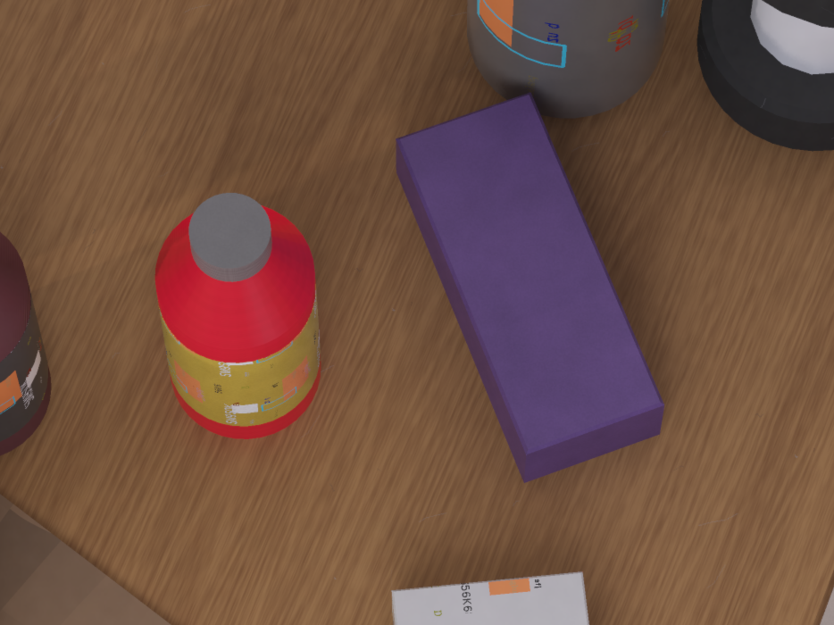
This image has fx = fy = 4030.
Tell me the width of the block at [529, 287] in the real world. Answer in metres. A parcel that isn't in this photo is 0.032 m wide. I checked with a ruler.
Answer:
0.06 m
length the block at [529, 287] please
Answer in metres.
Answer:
0.15 m
